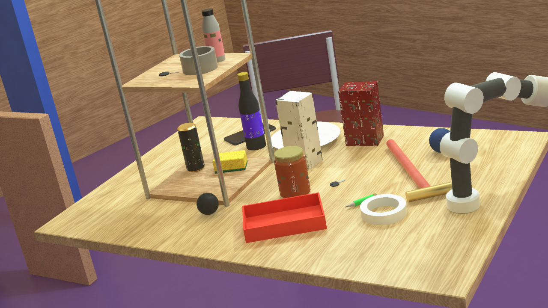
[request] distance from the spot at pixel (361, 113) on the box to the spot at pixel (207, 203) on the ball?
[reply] 0.53 metres
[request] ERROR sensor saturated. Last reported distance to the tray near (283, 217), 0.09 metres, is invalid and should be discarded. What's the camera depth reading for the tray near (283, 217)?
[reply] 1.96 metres
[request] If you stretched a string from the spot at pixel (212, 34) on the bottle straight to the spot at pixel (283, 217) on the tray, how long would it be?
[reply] 0.52 metres
